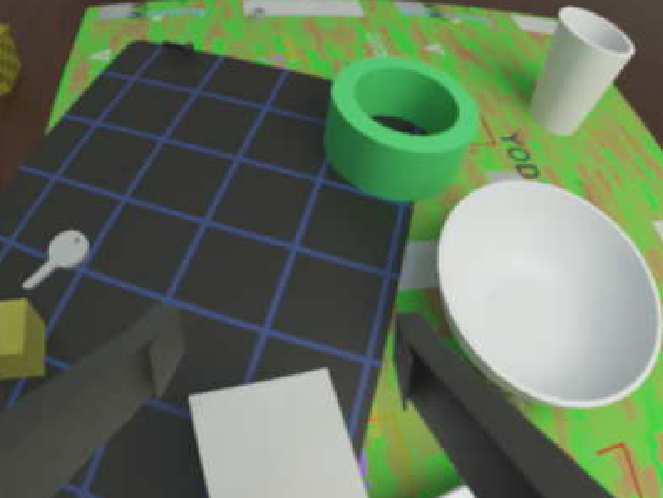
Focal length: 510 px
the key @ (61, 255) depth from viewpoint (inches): 11.2
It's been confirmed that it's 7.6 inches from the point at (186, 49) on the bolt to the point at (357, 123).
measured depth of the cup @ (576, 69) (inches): 14.3
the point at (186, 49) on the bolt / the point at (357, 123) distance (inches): 7.6
